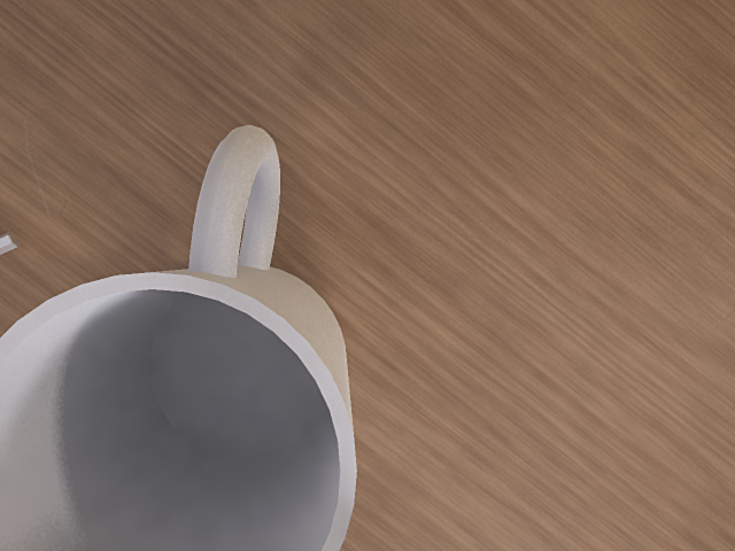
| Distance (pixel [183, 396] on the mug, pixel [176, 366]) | 11 mm |
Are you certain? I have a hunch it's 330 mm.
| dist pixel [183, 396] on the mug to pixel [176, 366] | 11 mm |
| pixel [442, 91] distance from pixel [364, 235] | 60 mm |
